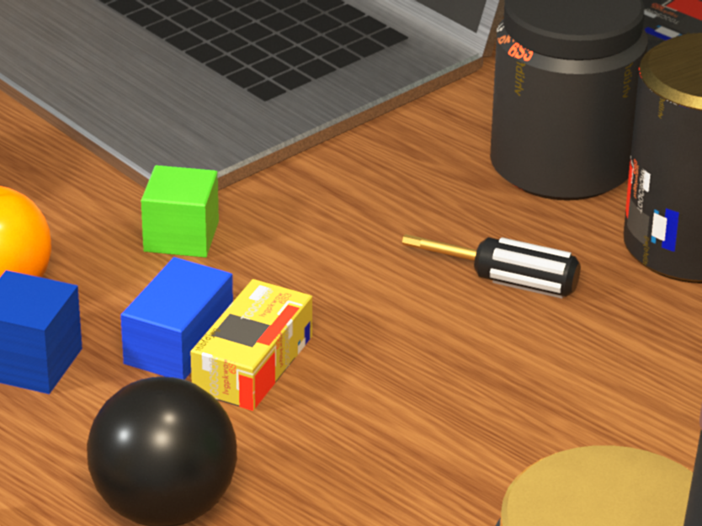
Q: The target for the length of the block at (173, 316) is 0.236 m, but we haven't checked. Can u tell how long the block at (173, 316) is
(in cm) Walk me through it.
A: Depth ~ 113.0 cm
Endpoints: (140, 368), (202, 265)
Span in pixels = sqrt((202 - 140)**2 + (368 - 265)**2) = 120 px
Focal length ~ 2300 px
Real span = depth * span in pixels / focal length = 113.0 * 120 / 2300 = 5.9 cm
